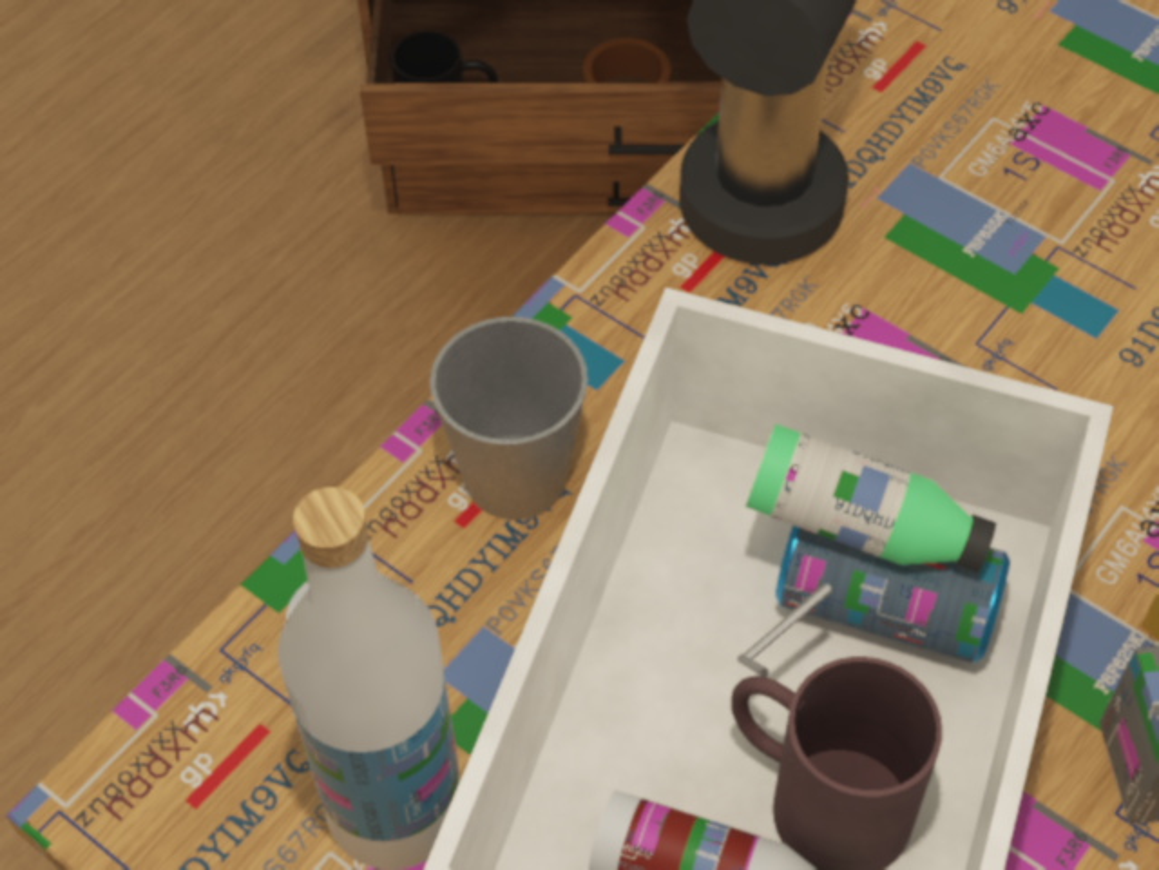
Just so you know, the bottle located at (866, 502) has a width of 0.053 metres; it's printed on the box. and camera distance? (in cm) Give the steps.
Real size ~ 5.3 cm (given)
Edges: (860, 547), (890, 464)
Size in pixels = sqrt((890 - 860)**2 + (547 - 464)**2) = 88 px
Focal length ~ 1890 px
Distance from the camera = focal length * real size / size in pixels = 1890 * 5.3 / 88 = 113.8 cm
